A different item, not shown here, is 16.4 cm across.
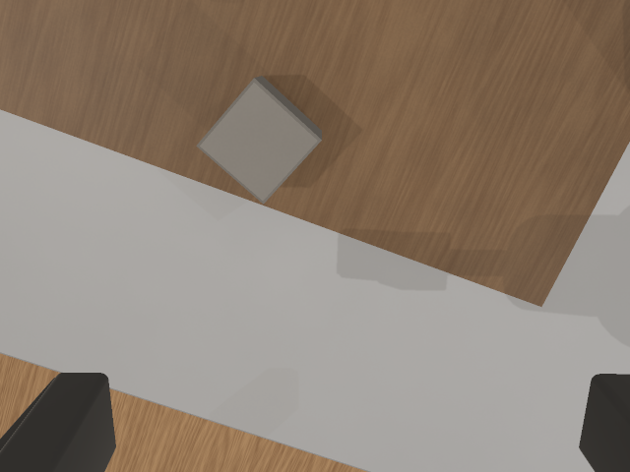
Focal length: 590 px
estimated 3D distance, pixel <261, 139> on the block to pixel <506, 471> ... 18.8 cm
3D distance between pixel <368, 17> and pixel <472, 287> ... 11.3 cm
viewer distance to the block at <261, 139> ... 19.3 cm
